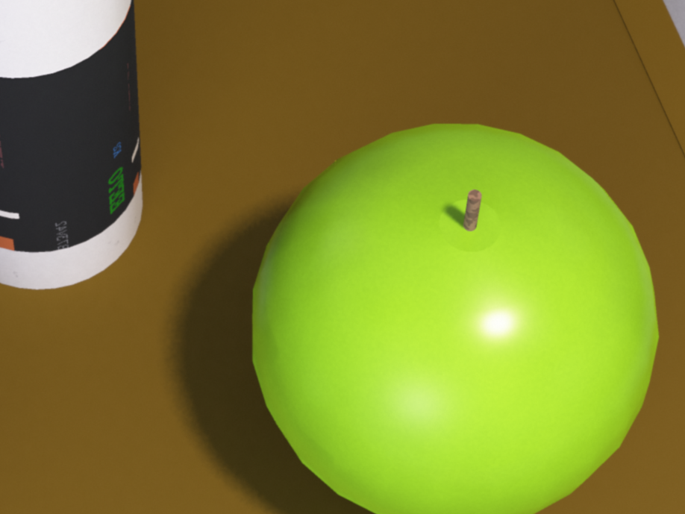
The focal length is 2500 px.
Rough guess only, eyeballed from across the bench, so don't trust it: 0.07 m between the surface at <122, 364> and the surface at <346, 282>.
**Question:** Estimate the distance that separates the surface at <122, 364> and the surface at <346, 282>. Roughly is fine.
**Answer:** 0.08 m.

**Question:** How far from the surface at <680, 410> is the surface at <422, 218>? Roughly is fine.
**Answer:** 0.09 m.

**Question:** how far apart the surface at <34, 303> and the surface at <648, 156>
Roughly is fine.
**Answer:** 0.14 m.

